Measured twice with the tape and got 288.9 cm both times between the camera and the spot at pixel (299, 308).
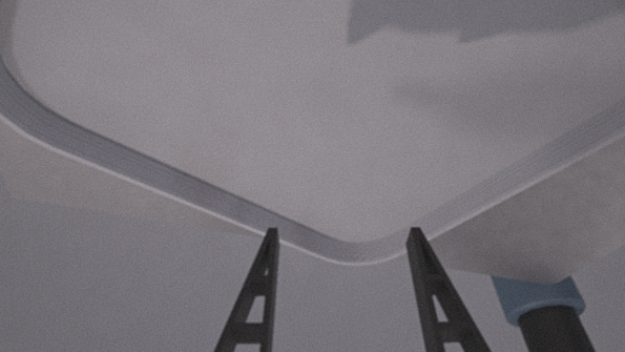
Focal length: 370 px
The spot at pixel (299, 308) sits 288.9 cm from the camera.
